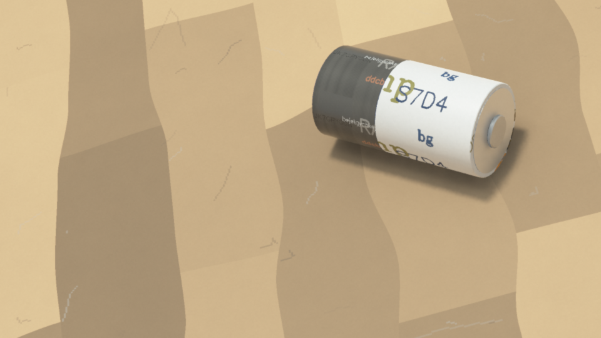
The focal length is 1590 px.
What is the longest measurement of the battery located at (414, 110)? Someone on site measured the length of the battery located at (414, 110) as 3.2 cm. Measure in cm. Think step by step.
Physical span ≈ 3.2 cm (given)
There's nothing to calculate: the length is 3.2 cm.
